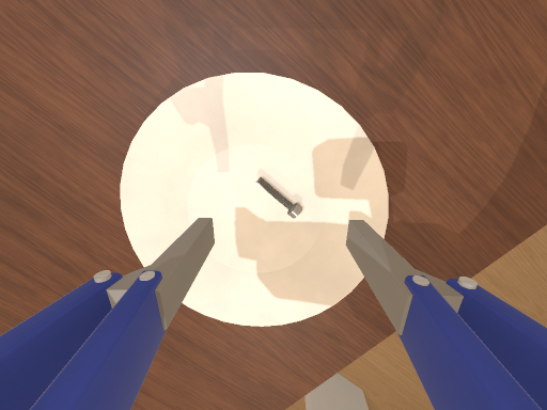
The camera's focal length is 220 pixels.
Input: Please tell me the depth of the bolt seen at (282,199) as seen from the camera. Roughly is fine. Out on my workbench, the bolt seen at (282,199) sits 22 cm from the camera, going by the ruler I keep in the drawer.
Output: 22 cm.
